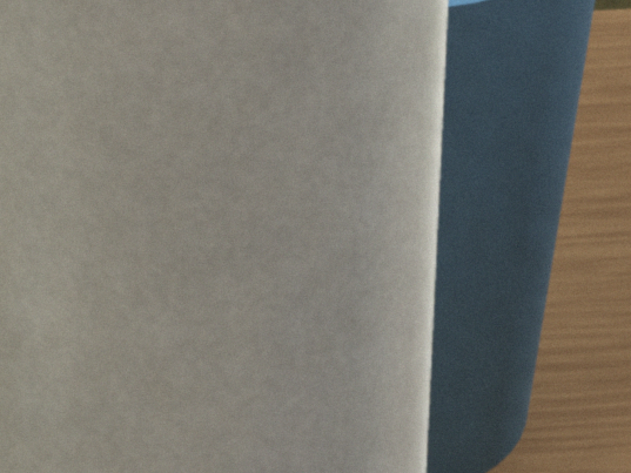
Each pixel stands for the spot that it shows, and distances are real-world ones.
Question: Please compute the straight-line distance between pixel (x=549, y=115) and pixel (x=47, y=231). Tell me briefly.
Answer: Somewhere around 0.394 meters.

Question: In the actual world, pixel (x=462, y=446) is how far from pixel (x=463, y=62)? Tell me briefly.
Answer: Around 0.088 meters, point to point.

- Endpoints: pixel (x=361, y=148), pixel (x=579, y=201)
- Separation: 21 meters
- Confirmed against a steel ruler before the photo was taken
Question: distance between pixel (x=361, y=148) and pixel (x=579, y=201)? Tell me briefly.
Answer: 21 meters can't be right. It looks like about 0.504 meters.

